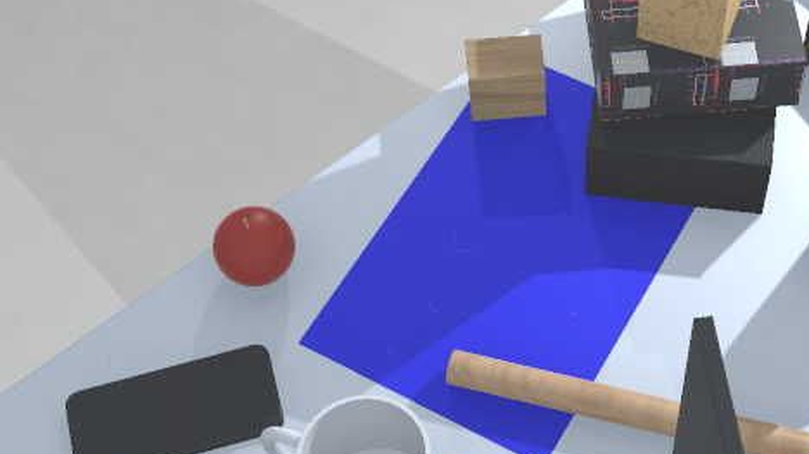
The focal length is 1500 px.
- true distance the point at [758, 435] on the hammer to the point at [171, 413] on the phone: 16.2 in
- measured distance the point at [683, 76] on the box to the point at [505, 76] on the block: 5.9 in
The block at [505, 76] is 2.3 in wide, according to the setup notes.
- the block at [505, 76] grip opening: 2.3 in
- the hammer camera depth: 40.3 in
